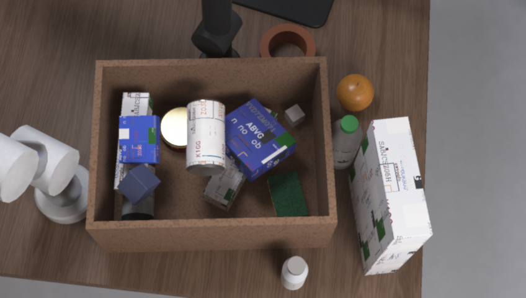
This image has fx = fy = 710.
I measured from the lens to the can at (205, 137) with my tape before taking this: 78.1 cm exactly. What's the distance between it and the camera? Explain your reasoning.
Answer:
Depth ~ 78.1 cm (given)
There's nothing to calculate: the depth is 78.1 cm.
